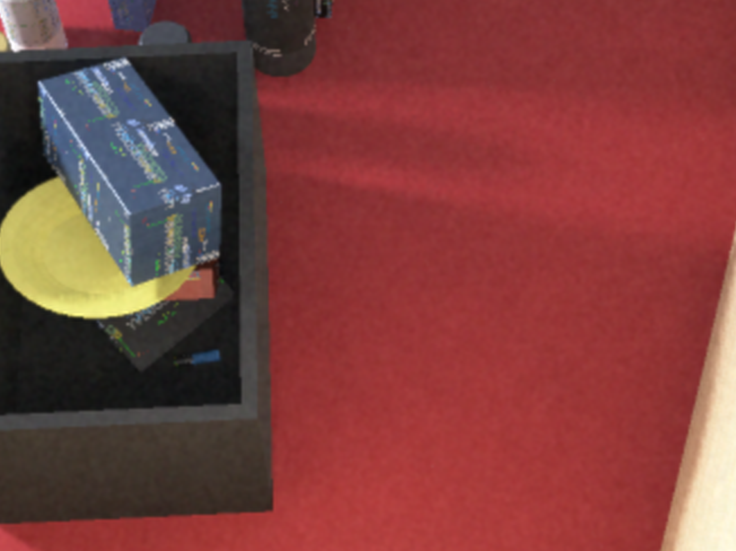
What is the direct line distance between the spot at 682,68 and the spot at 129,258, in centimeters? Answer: They're about 69 centimetres apart.
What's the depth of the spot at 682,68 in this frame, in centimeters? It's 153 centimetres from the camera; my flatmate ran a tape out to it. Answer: It's 153 centimetres away.
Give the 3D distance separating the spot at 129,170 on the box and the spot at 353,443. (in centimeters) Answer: I get 33 centimetres.
